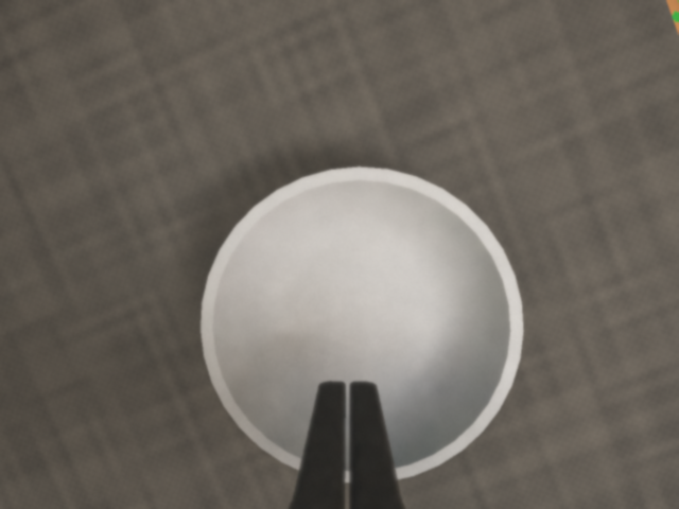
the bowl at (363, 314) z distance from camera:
13 cm
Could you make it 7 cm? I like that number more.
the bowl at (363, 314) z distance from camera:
13 cm
